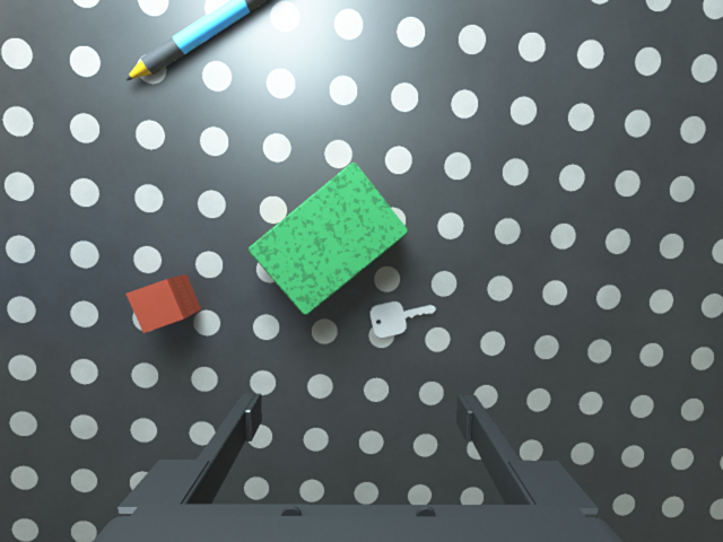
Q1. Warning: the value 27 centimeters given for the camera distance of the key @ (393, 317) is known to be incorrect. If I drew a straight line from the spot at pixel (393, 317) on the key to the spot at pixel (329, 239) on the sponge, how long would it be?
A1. 8.3 centimeters

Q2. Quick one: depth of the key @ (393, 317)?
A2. 26.6 centimeters

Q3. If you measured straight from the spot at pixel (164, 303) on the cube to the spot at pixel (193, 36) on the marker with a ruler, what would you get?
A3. 17.9 centimeters

